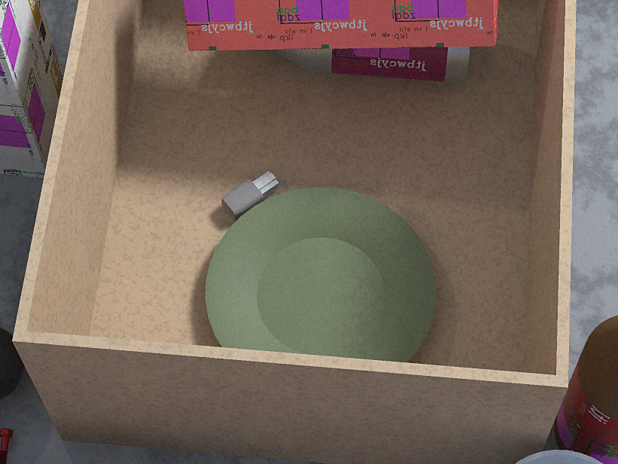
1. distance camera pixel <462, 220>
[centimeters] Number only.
103.2
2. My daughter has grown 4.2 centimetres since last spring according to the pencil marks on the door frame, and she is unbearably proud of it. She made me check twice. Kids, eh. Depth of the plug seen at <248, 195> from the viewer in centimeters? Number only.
102.6
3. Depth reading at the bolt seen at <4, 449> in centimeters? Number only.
96.1
